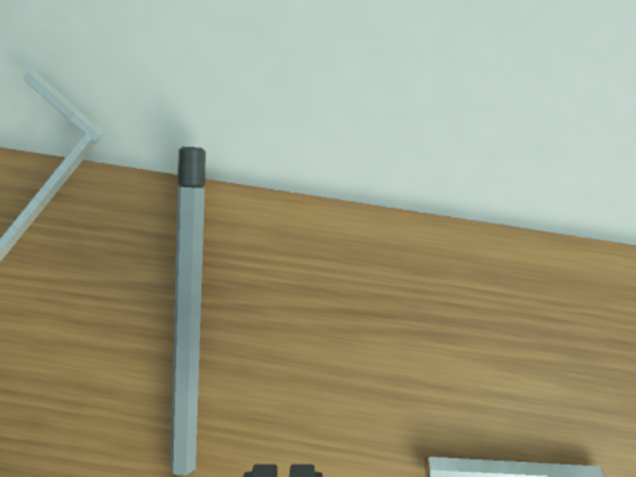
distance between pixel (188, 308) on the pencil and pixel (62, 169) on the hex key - 0.055 meters
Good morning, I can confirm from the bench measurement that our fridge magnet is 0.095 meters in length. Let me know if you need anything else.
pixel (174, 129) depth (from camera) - 0.153 meters
